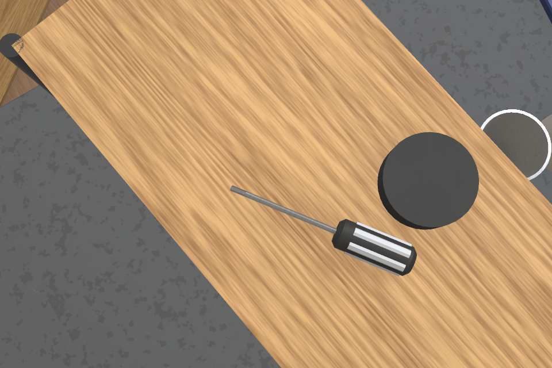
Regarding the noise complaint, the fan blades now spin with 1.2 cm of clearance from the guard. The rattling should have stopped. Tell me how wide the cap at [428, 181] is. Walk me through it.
Depth ~ 39.3 cm
Opposite edges: (393, 217), (463, 147)
Apparent size = sqrt((463 - 393)**2 + (217 - 147)**2) = 99 px
Focal length ~ 620 px
Physical size = depth * apparent size / focal length = 39.3 * 99 / 620 = 6.3 cm
